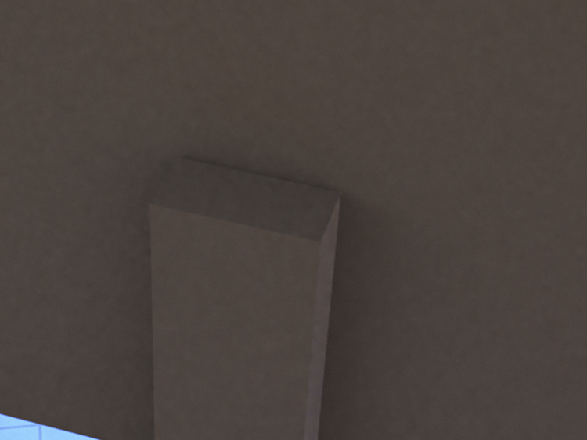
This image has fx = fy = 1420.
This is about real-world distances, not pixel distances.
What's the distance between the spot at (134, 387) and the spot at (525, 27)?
~8.8 inches

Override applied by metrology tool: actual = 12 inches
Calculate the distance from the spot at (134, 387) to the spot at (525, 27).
12 inches

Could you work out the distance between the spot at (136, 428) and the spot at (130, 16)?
~10.2 inches

